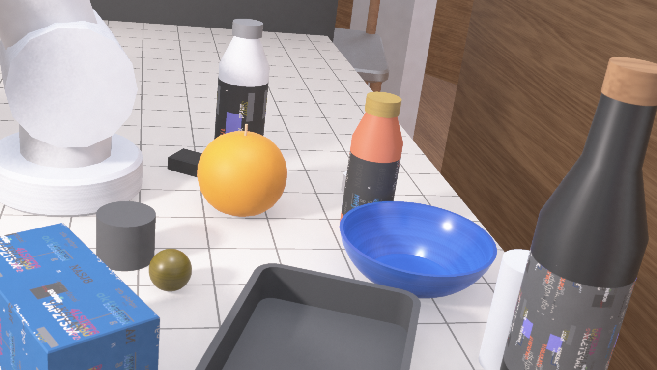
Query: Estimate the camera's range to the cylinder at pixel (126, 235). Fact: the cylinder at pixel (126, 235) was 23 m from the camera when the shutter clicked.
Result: About 23 inches, going by the photo. Is 23 m a typo?
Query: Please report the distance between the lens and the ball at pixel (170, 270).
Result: 22 inches
